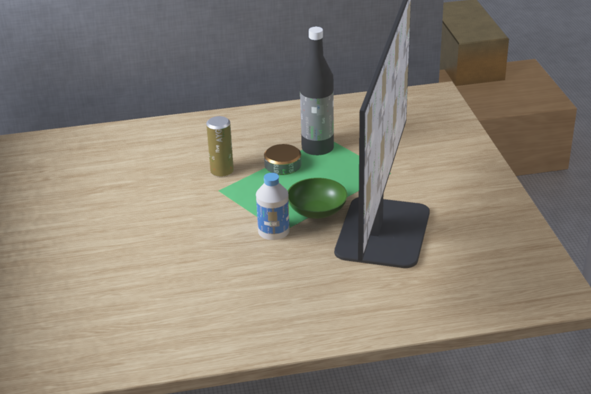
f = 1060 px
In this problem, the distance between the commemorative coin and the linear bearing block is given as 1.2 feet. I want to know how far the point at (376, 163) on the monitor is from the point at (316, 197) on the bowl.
1.2 feet
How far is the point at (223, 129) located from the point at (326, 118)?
0.8 feet
